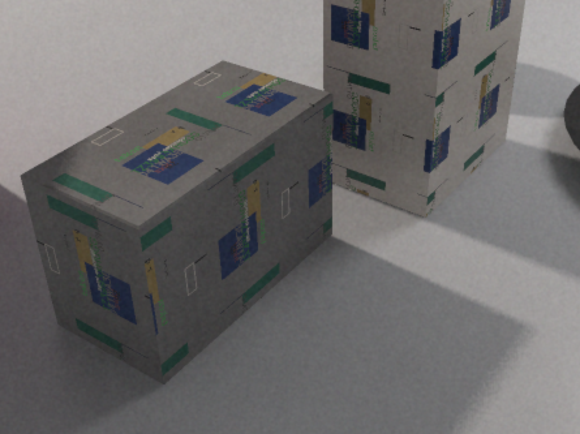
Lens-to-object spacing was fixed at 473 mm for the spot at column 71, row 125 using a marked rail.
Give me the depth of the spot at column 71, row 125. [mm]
473 mm
